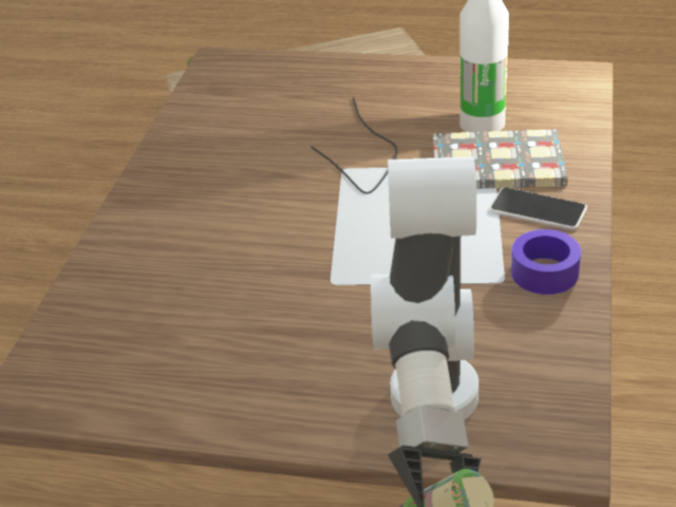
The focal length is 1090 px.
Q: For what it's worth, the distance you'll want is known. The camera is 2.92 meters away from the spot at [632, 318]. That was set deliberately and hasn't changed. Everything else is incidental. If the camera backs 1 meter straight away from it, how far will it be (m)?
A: Going by the figure you gave, it's 3.92 meters.
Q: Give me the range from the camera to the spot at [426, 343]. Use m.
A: That's 1.34 meters.
